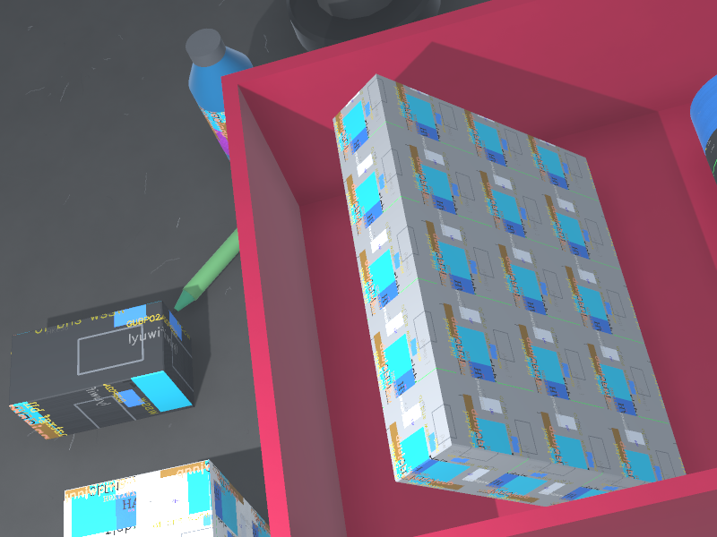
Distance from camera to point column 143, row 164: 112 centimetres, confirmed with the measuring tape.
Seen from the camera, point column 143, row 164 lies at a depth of 112 centimetres.
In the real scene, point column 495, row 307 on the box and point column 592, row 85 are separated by 27 centimetres, point to point.
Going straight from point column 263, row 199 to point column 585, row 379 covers 27 centimetres.
